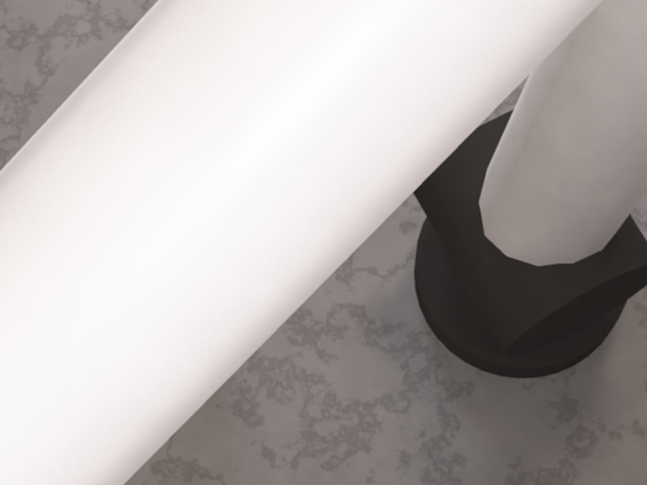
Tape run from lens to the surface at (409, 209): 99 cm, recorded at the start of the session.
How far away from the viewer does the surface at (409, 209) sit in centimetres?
According to the information above, 99 cm.
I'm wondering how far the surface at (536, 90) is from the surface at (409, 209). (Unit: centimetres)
29 cm
